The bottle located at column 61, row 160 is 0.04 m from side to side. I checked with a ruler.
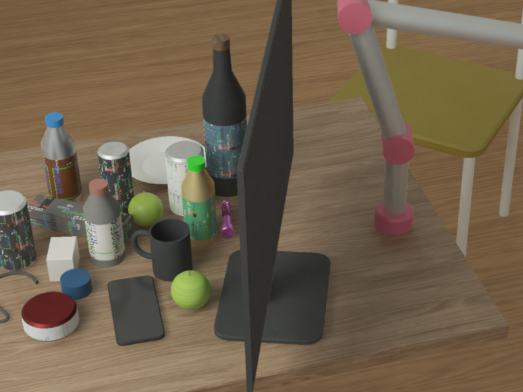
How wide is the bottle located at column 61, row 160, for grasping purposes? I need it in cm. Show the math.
Actual span ≈ 4.0 cm (given)
Answer: 4.0 cm
